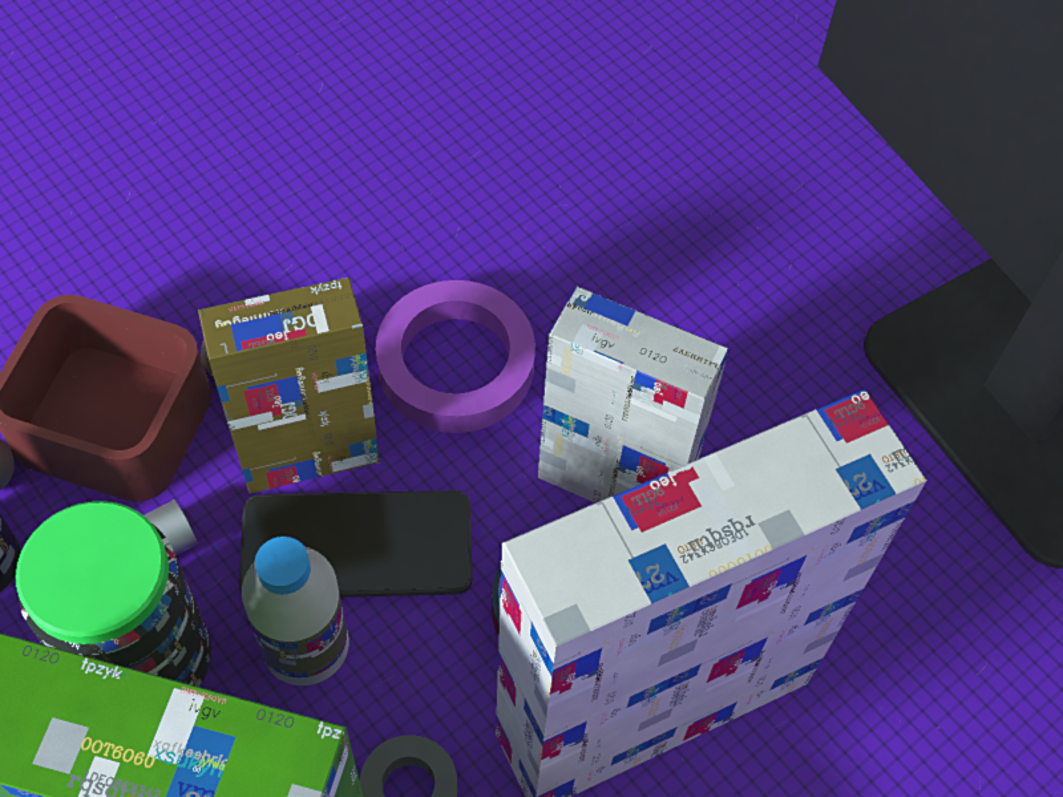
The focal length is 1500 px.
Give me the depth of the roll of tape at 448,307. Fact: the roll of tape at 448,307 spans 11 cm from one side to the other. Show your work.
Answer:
True size ≈ 11.0 cm (given)
Endpoints: (376, 356), (534, 356)
Size in the image = 534 − 376 = 158 px
Distance from the camera = focal length × true size ÷ size in the image = 1500 × 11.0 ÷ 158 = 104.4 cm
